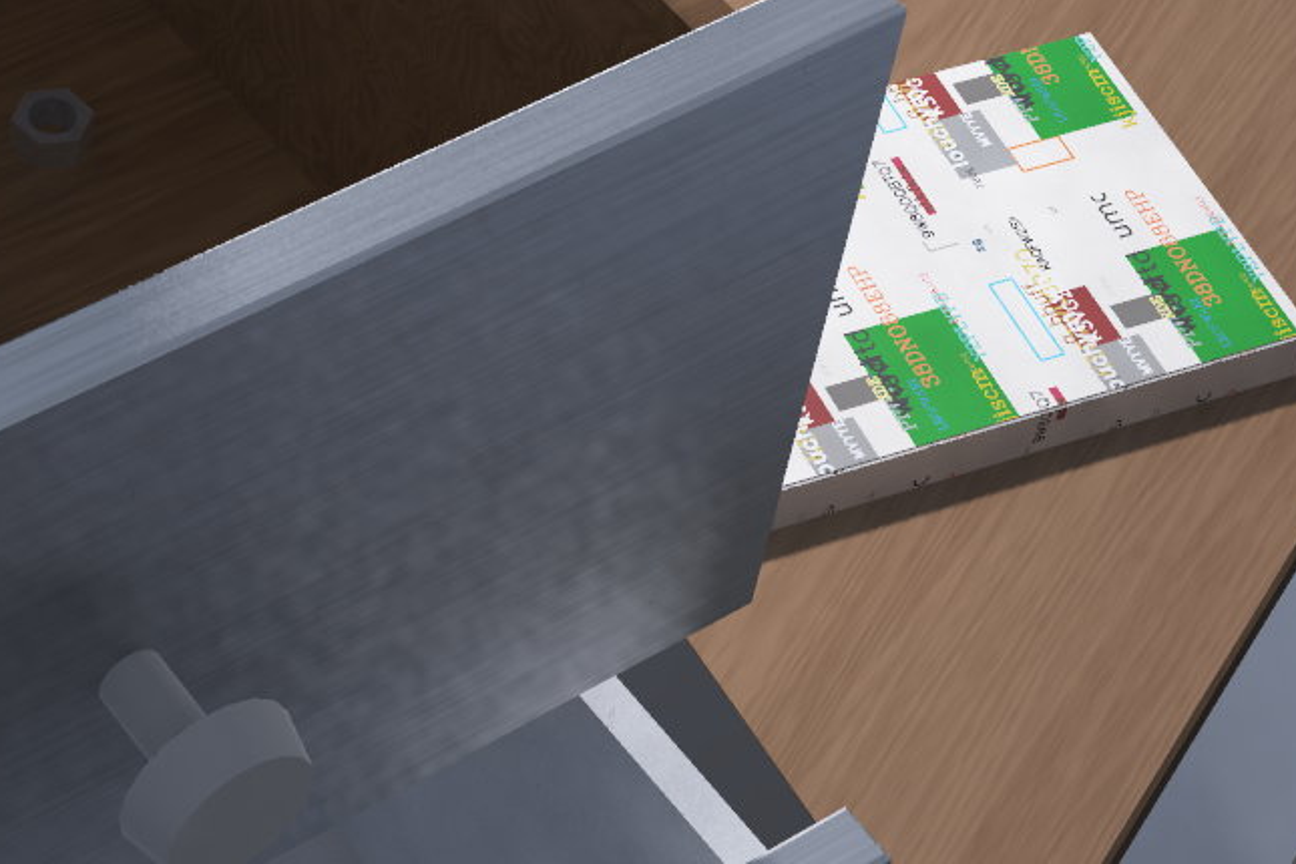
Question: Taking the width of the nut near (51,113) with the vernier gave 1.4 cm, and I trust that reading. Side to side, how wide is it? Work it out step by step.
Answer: Physical size ≈ 1.4 cm, as given
So the width is 1.4 cm.
